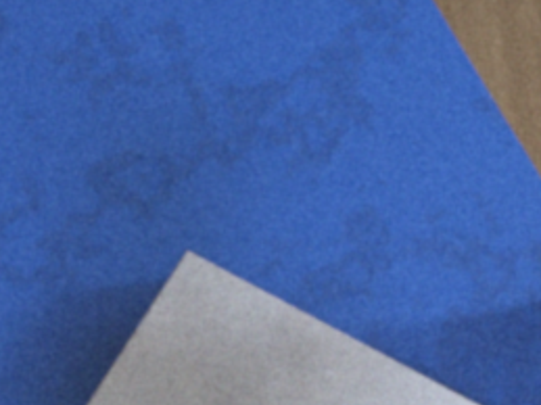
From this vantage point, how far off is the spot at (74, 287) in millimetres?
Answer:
Around 400 millimeters
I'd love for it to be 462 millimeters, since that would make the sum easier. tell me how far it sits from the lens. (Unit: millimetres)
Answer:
Around 400 millimeters
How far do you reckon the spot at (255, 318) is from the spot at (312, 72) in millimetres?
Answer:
Around 124 millimeters
